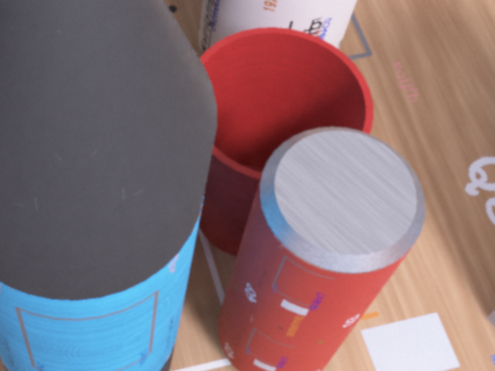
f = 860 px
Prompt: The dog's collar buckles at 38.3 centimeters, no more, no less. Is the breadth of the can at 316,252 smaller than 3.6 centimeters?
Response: No.

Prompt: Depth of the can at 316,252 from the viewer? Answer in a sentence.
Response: Measured from the camera, the can at 316,252 is 26.1 centimeters away.

